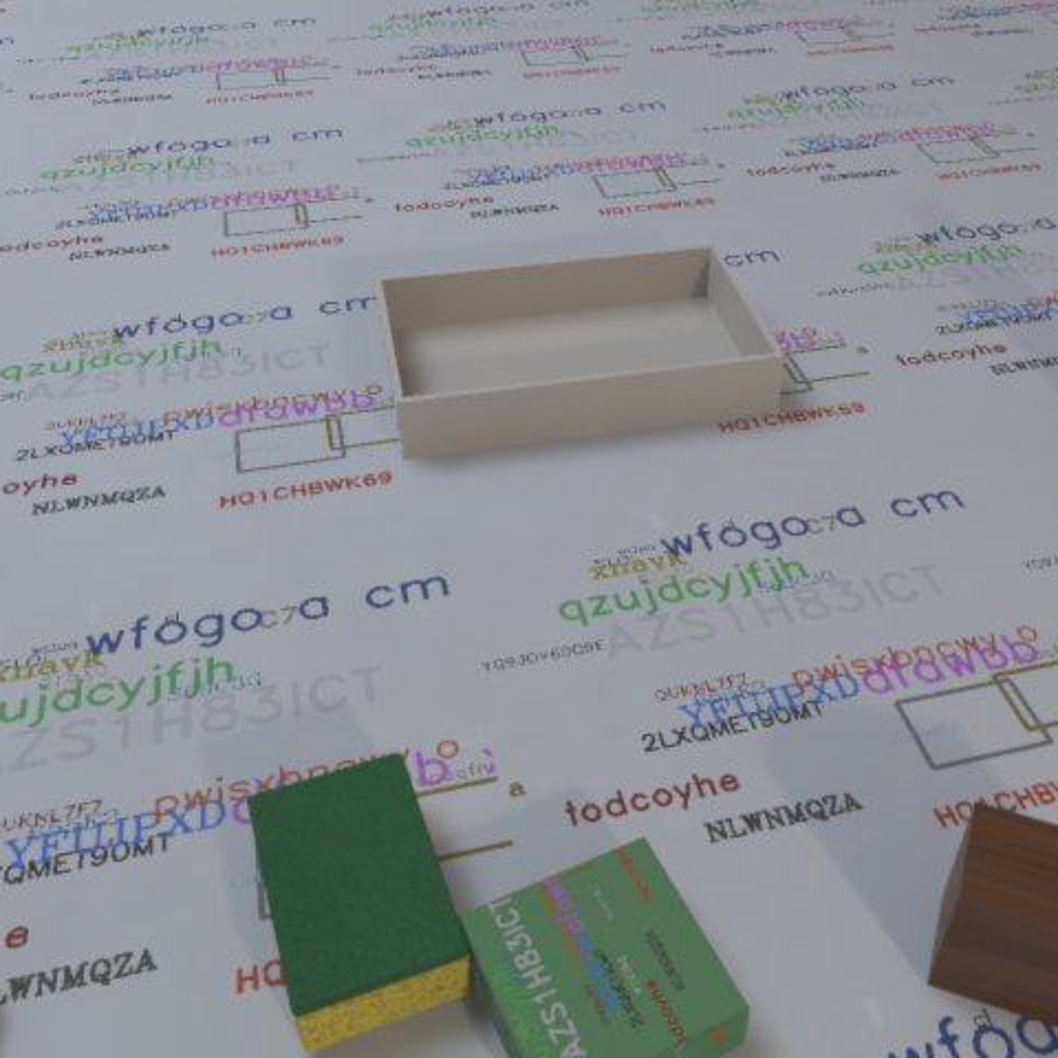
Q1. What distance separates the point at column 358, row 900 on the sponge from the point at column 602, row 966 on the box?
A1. Estimated: 0.096 meters.

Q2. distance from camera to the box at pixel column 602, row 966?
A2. The box at pixel column 602, row 966 sits about 0.44 meters away.

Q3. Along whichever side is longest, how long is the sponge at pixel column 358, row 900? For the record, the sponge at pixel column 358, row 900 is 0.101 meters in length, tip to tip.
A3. That's given as 0.101 meters.

